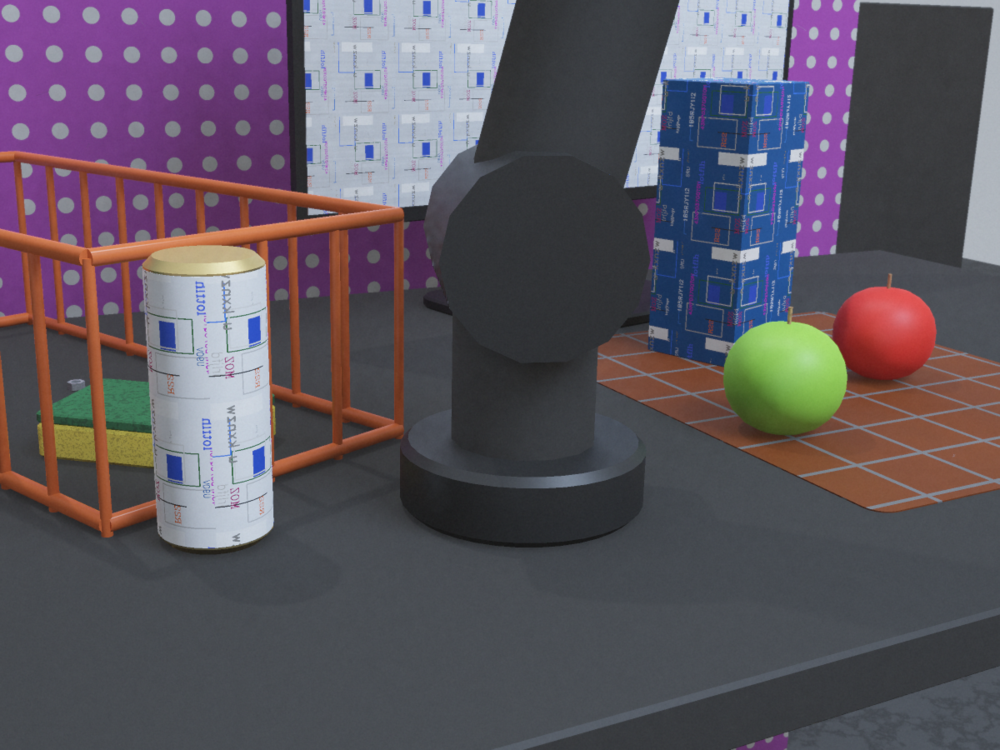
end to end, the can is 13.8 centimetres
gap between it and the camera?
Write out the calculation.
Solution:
Physical size = 13.8 cm (given)
Endpoints: (203, 246), (214, 553)
Size in pixels = √((214 − 203)² + (553 − 246)²) = 307 px
Focal length ≈ 1210 px
Depth = focal length × physical size / size in pixels = 1210 × 13.8 / 307 = 54.4 cm
